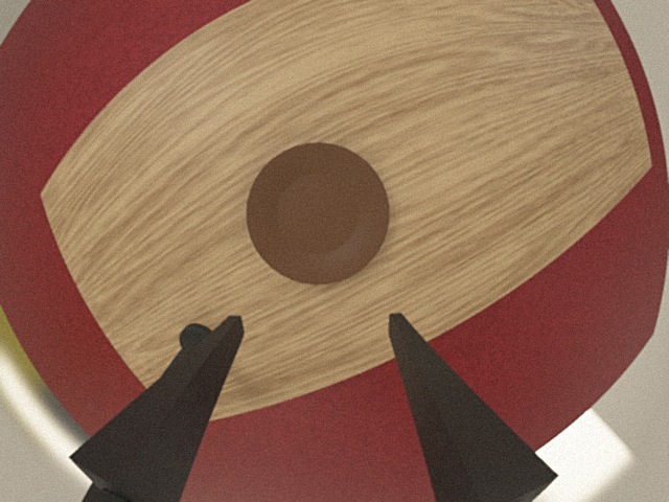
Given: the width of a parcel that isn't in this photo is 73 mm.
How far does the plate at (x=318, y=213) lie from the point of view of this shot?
Somewhere near 427 mm.
